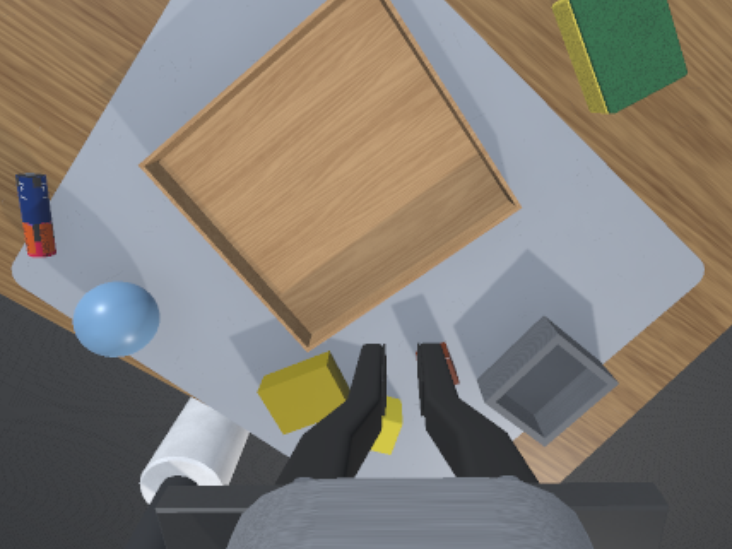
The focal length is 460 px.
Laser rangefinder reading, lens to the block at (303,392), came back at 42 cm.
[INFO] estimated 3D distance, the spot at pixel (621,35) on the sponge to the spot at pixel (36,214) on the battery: 45.8 cm
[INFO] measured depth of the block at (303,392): 42 cm
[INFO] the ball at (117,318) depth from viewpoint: 36.5 cm
